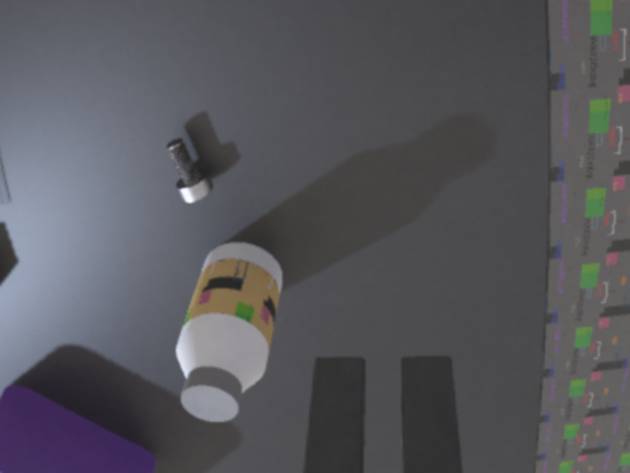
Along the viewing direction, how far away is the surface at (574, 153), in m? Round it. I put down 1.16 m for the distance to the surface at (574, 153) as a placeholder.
Approximately 1.17 m
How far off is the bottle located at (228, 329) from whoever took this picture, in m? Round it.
Approximately 0.33 m
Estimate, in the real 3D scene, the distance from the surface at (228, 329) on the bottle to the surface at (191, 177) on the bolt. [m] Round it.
Approximately 0.08 m
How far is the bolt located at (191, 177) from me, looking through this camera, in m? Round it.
Approximately 0.35 m
